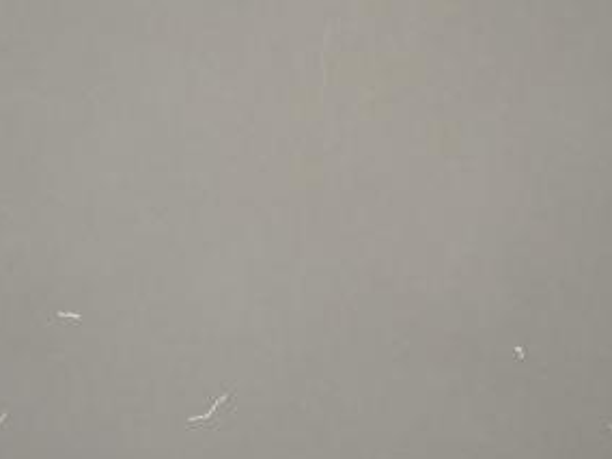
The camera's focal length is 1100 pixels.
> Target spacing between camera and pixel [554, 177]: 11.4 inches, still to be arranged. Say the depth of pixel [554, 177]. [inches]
7.3
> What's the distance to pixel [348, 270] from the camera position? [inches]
7.2
